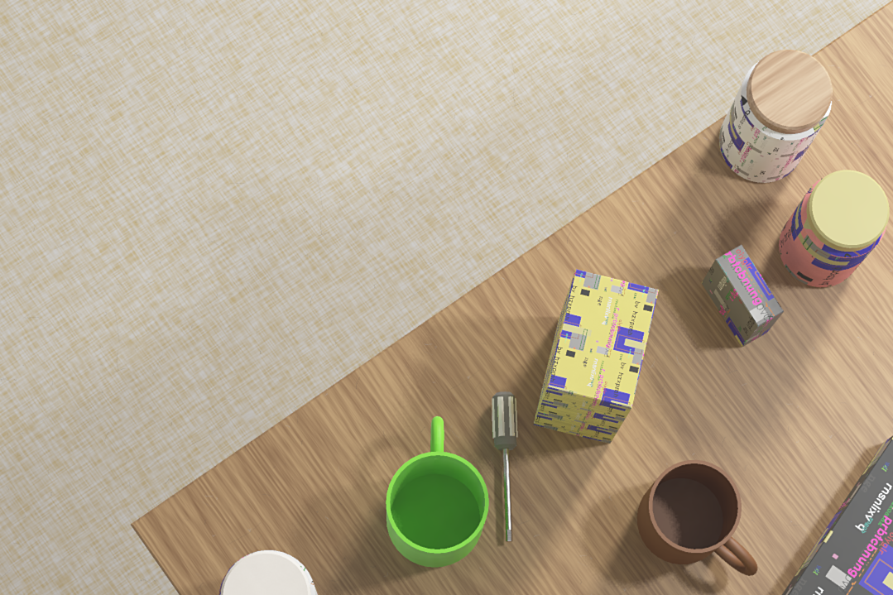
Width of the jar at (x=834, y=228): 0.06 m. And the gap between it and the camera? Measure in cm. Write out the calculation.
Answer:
True span = 6.0 cm (your figure)
Opposite edges: (800, 203), (868, 254)
Apparent span = sqrt((868 - 800)^2 + (254 - 203)^2) = 85 px
Focal length: about 1960 px
Depth = focal length * true span / apparent span = 1960 * 6.0 / 85 = 138.4 cm
